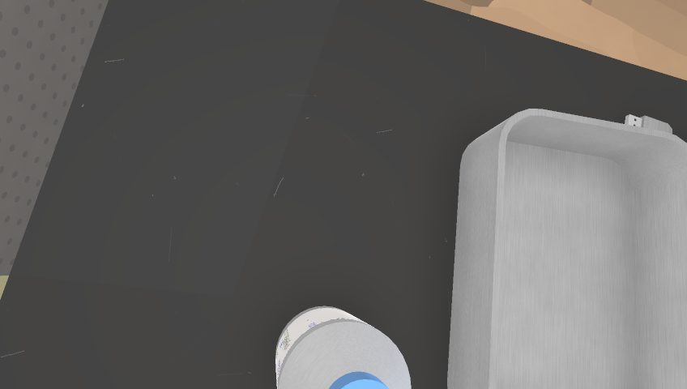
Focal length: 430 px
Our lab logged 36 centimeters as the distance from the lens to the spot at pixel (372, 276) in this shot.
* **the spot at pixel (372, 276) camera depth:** 36 centimeters
